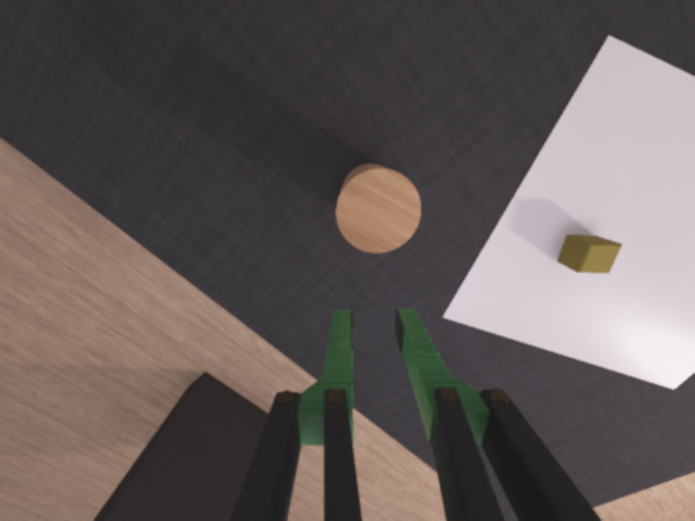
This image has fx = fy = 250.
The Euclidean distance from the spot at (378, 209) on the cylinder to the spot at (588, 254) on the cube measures 18 cm.
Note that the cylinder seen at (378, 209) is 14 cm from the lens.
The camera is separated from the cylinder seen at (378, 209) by 14 cm.
